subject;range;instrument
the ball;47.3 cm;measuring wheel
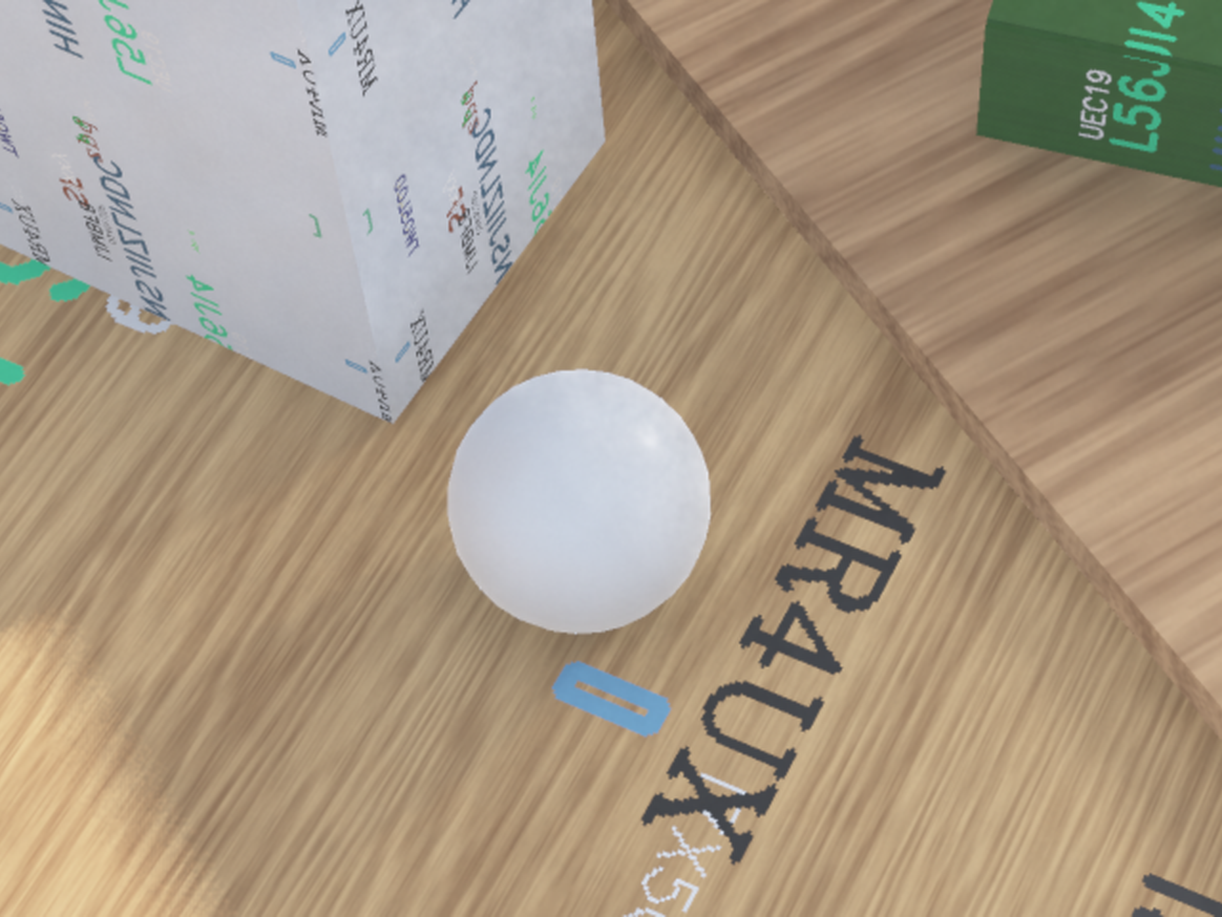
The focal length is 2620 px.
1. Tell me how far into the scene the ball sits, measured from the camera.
47.3 cm.
